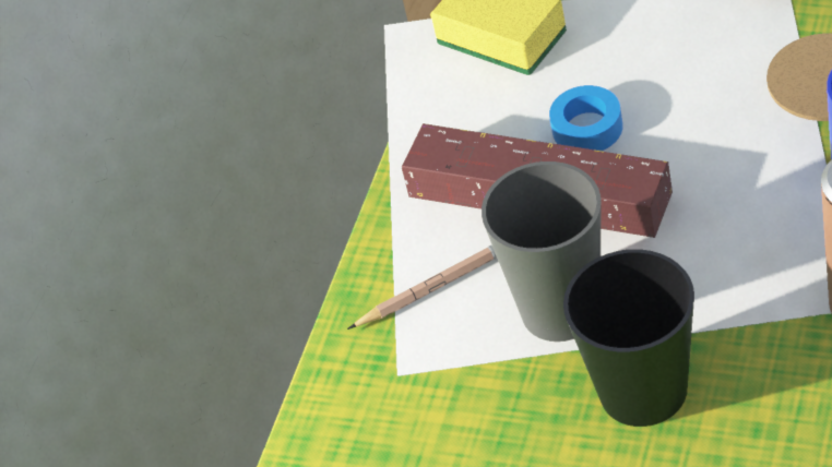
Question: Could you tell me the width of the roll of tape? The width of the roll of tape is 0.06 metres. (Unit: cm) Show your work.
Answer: True size = 6.0 cm (from the question)
There's nothing to calculate: the width is 6.0 cm.
